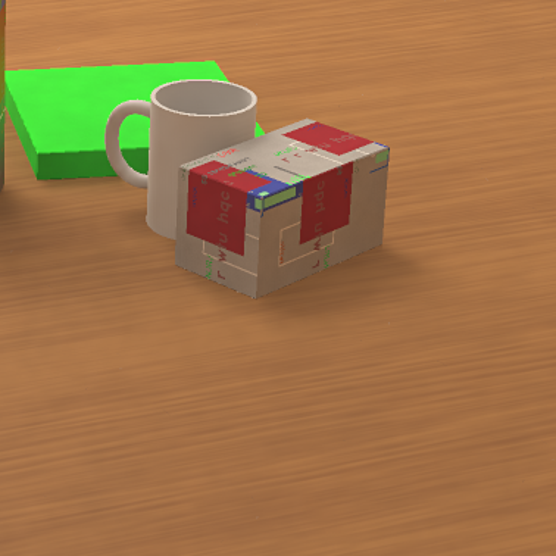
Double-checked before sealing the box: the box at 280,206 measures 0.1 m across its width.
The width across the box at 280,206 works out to 0.1 m.
